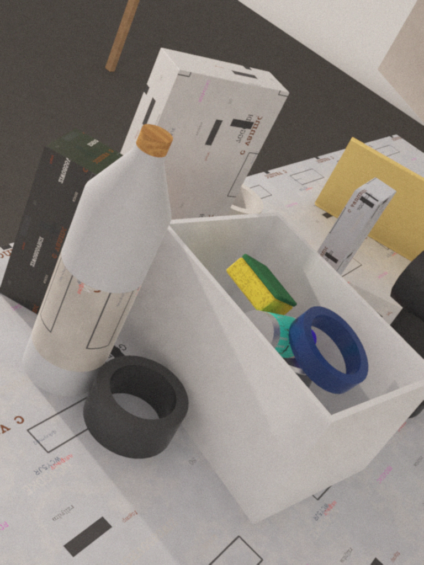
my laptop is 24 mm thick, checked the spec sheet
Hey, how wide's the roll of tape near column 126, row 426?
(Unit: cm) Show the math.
Distance from the camera ≈ 75.3 cm
Endpoints: (92, 386), (177, 428)
Apparent size = √((177 - 92)² + (428 - 386)²) = 95 px
Focal length ≈ 720 px
True size = distance from the camera × apparent size / focal length = 75.3 × 95 / 720 = 9.9 cm
